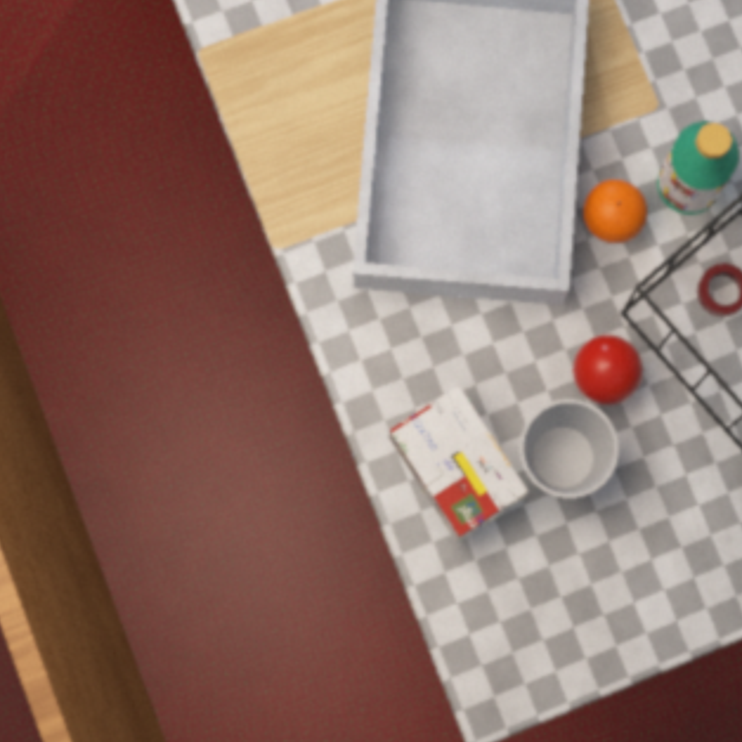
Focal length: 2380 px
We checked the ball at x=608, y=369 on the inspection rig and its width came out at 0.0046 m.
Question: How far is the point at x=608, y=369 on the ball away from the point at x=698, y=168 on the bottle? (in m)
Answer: Roughly 0.2 m

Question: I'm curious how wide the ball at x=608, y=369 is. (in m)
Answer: It looks closer to 0.06 m, so I'd double-check that 0.0046 m.

